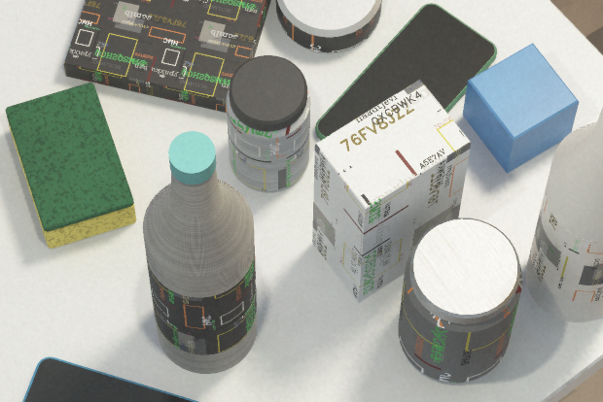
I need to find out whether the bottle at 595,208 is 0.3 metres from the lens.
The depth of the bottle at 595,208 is 1.54 metres.
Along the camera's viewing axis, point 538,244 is 1.65 metres out.
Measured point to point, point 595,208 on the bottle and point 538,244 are 0.12 metres apart.
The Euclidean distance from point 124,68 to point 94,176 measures 0.11 metres.
